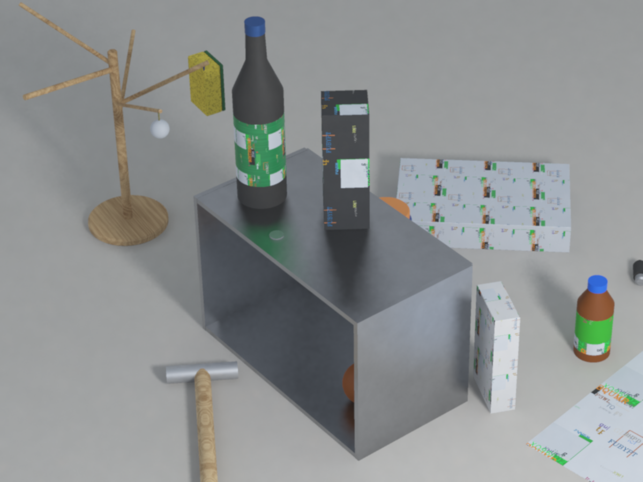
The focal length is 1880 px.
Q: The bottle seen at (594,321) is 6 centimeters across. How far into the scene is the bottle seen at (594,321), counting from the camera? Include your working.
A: Actual size ~ 6.0 cm (your figure)
Opposite edges: (576, 317), (612, 320)
Size in the image = sqrt((612 - 576)**2 + (320 - 317)**2) = 36 px
Depth = focal length * actual size / size in the image = 1880 * 6.0 / 36 = 313.3 cm
